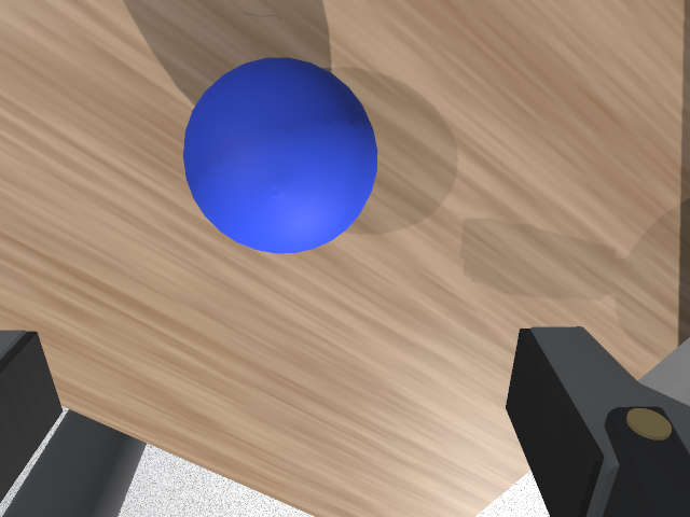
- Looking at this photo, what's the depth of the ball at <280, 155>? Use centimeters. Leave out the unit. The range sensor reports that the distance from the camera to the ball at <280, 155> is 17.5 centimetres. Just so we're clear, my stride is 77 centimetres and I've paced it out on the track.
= 17.5
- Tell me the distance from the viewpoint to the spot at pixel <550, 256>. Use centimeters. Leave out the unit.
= 28.6
